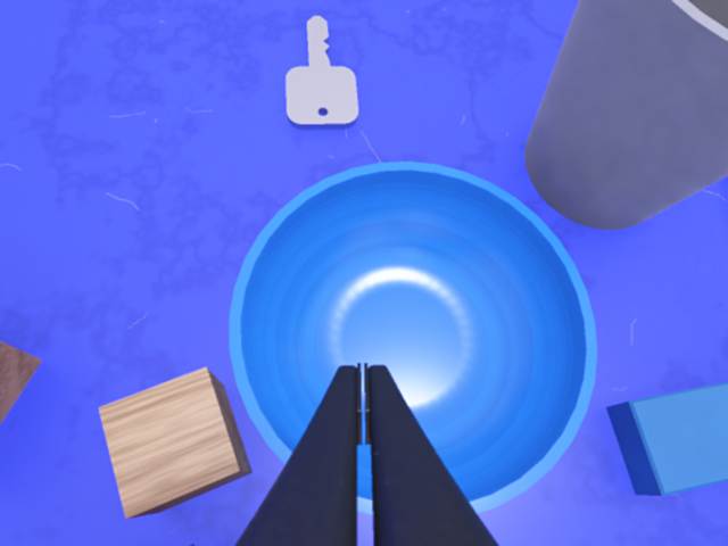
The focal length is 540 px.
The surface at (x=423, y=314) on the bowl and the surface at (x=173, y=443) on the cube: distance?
About 8.5 cm
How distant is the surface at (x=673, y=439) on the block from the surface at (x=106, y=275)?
About 18.4 cm
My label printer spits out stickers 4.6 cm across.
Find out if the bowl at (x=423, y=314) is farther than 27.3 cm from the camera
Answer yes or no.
No
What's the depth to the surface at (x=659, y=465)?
About 15.4 cm
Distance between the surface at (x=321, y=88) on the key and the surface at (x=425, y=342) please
About 10.7 cm
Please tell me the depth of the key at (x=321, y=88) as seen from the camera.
About 20.8 cm
